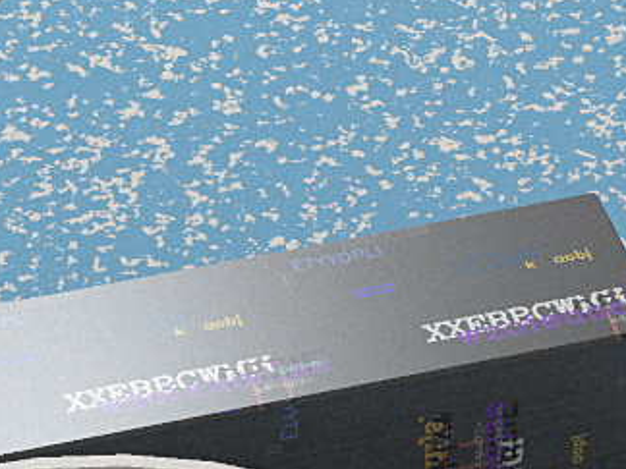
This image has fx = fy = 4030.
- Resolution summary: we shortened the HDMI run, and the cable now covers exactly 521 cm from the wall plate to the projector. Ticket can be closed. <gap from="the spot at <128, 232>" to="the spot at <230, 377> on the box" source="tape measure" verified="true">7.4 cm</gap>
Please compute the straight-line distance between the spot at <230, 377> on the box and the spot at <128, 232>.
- It's 7.4 cm, as stated.
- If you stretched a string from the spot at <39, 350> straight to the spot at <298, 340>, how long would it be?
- Straight line: 3.7 cm.
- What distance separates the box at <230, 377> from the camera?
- It's 56.9 cm away.
